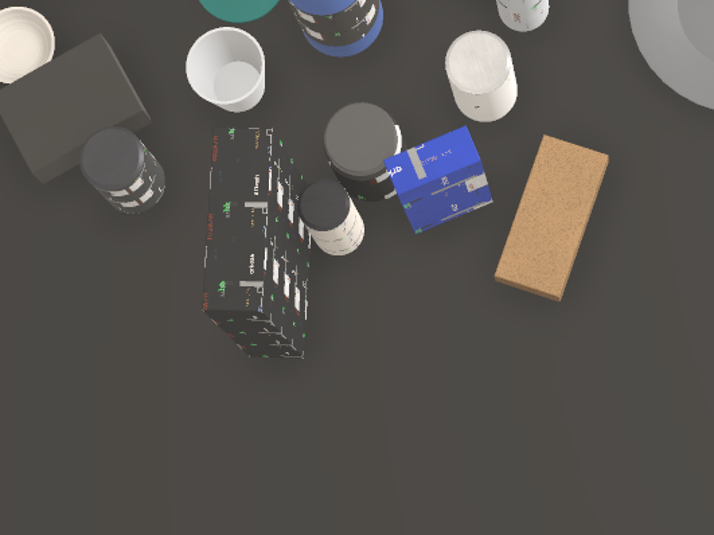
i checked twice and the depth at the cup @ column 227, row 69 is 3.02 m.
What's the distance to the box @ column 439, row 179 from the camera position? Around 2.76 m.
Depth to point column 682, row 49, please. Around 2.96 m.
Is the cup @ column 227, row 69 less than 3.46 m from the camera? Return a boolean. True
